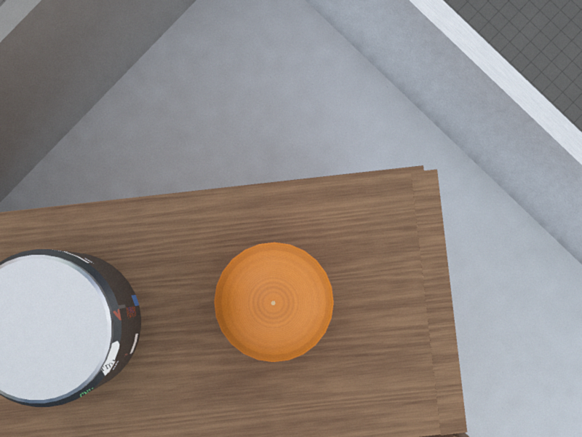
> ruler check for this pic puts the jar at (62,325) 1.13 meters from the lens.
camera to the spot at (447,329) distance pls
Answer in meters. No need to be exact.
1.32
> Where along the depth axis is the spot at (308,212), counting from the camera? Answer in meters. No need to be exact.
1.32
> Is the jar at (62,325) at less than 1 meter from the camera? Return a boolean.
False
